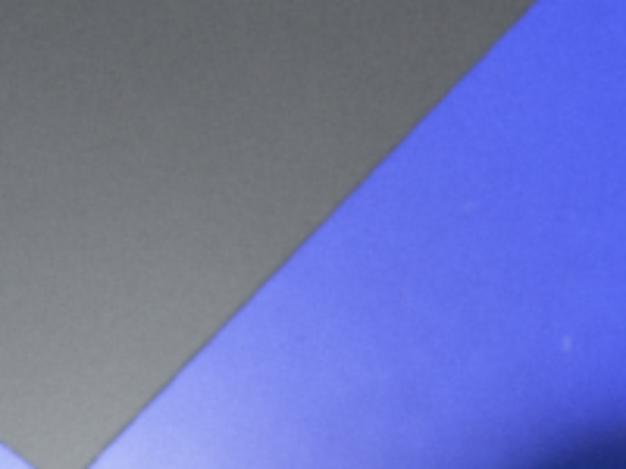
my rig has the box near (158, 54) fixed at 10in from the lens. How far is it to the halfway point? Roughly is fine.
Going by the figure you gave, it's 5in.
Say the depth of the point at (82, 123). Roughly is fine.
The camera sees the point at (82, 123) at a depth of 10in.
